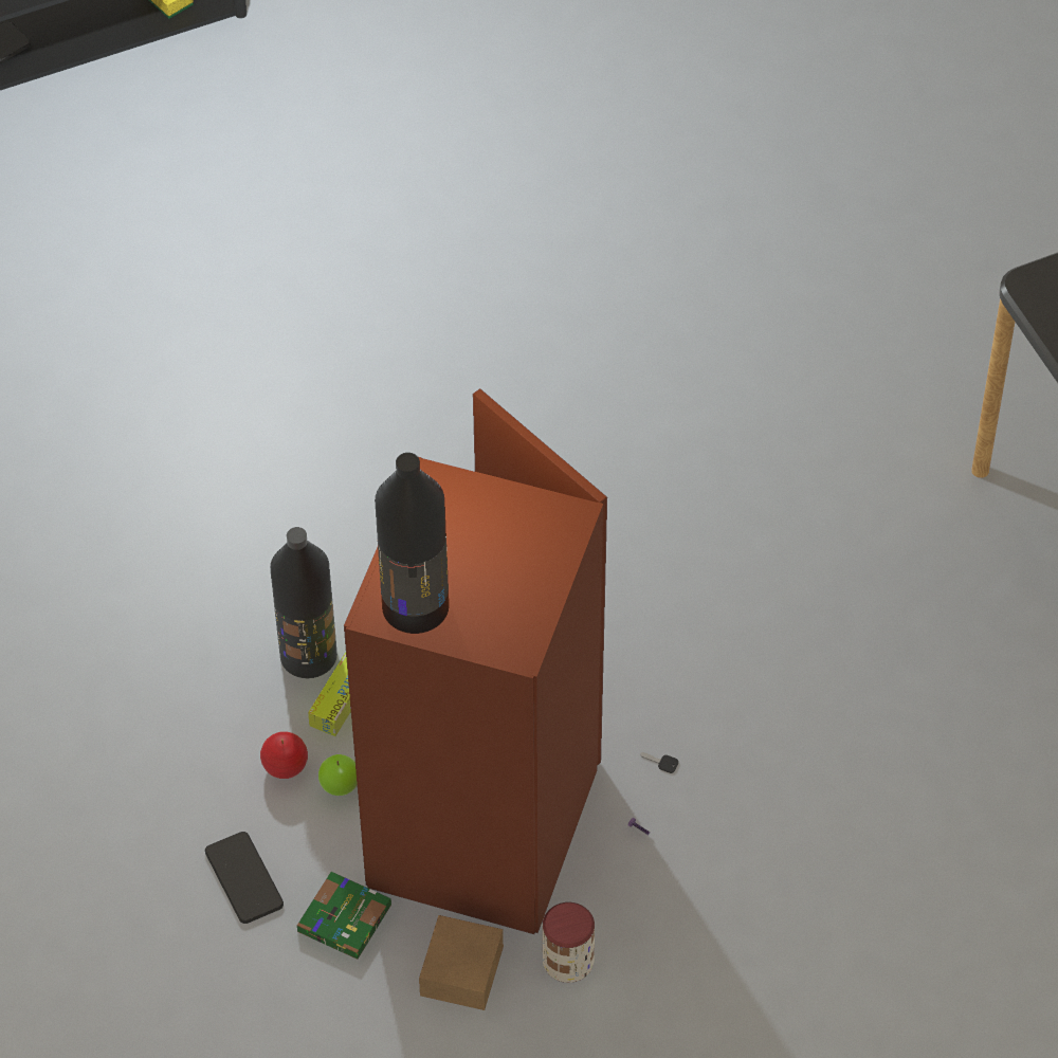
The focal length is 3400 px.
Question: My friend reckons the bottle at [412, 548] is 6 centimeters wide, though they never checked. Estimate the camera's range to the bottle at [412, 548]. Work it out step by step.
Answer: Actual size ~ 8.7 cm
Edge pixels: (377, 544), (446, 541)
Size in the image = sqrt((446 - 377)**2 + (544 - 541)**2) = 69 px
Distance from the camera = focal length * actual size / size in the image = 3400 * 8.7 / 69 = 428.7 cm
